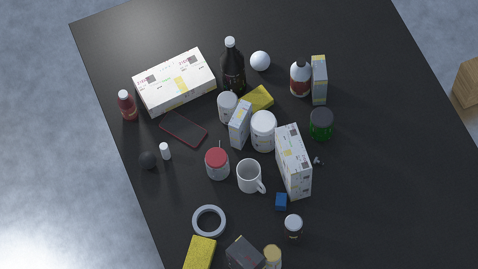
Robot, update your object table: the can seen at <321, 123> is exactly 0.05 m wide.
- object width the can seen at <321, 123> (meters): 0.05
